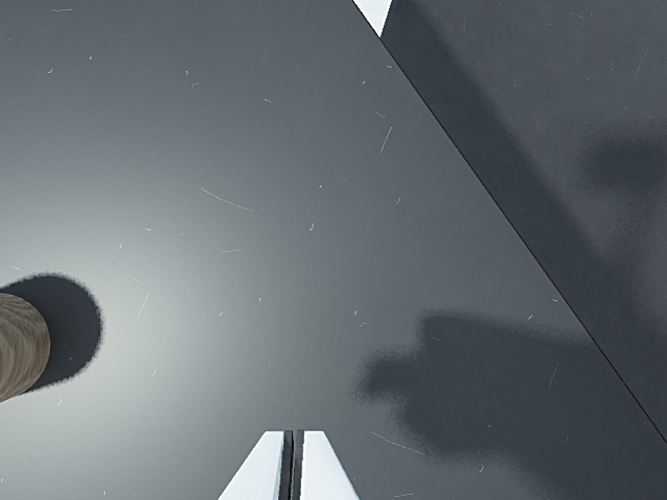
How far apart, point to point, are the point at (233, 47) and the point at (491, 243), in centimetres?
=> 19cm.
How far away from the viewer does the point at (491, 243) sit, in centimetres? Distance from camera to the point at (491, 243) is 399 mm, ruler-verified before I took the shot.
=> 39.9cm.
